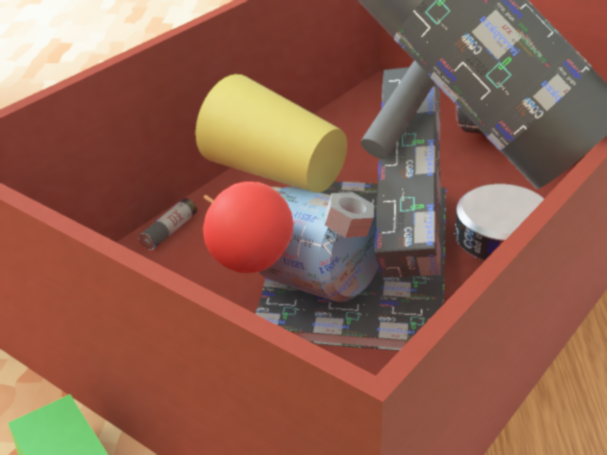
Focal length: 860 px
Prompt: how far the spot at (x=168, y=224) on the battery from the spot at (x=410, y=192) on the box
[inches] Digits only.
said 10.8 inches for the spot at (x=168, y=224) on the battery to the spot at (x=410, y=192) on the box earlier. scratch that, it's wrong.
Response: 9.5

